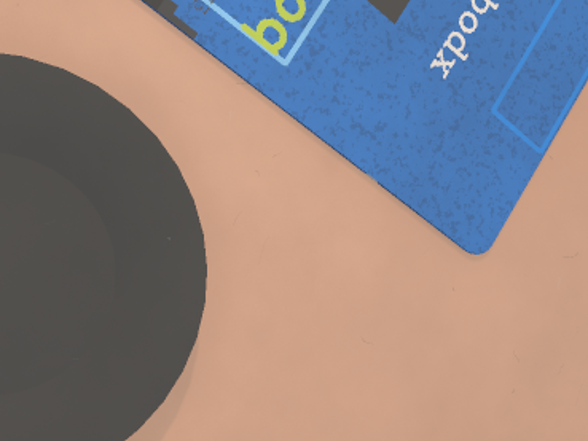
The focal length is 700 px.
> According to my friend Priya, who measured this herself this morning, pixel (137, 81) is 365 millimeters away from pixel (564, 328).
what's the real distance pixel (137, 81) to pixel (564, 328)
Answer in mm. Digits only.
365
